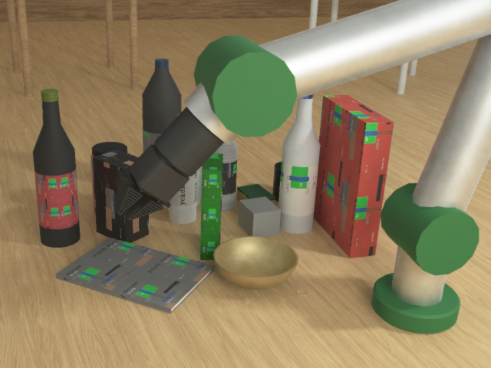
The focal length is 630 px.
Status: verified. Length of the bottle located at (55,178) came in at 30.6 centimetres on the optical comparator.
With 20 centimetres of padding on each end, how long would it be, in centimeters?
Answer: It works out to 70.6 centimetres.
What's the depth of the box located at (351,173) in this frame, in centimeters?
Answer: Depth: 120 centimetres.
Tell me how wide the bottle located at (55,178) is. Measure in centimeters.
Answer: 7.3 centimetres wide.
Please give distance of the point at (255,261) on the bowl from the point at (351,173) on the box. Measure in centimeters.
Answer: 24.7 centimetres
